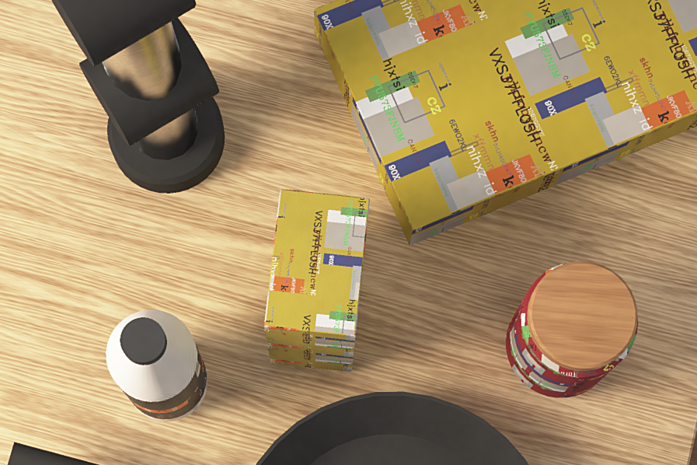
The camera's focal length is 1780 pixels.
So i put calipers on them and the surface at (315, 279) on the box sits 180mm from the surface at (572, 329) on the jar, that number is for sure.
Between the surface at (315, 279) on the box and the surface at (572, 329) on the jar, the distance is 180mm.
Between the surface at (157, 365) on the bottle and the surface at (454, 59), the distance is 344mm.
